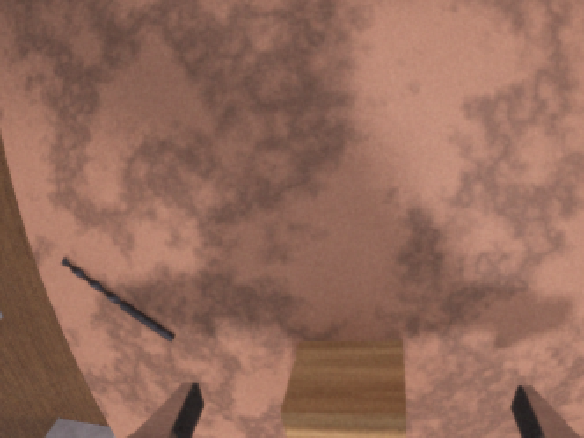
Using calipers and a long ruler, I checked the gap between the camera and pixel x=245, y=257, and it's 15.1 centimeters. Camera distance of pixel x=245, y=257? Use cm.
15.1 centimeters.
